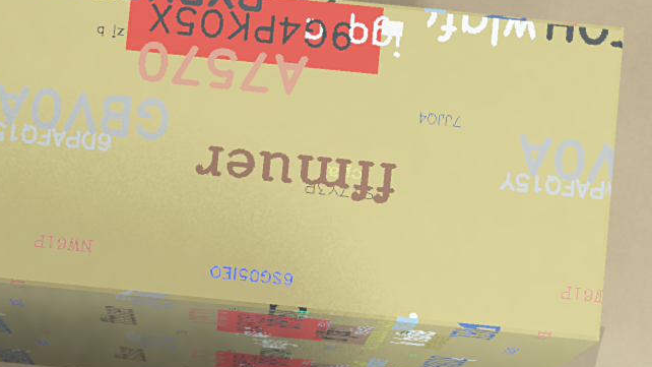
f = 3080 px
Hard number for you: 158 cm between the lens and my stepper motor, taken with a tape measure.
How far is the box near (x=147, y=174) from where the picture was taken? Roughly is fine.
Measured from the camera, the box near (x=147, y=174) is 57 cm away.
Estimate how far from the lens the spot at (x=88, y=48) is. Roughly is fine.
The spot at (x=88, y=48) is at a depth of 57 cm.
